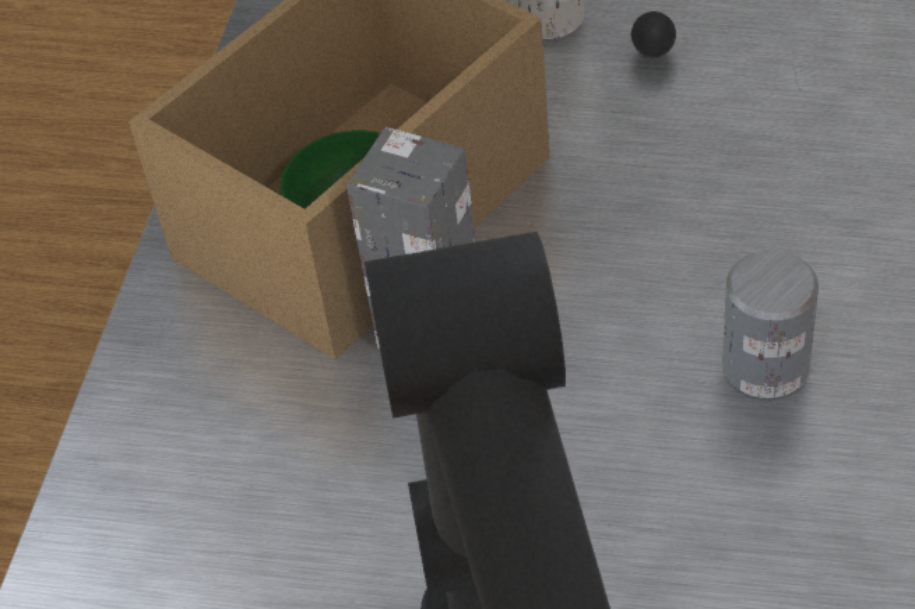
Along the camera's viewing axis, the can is 4.6 ft out.
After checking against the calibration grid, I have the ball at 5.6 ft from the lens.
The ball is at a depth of 5.6 ft.
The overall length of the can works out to 0.4 ft.
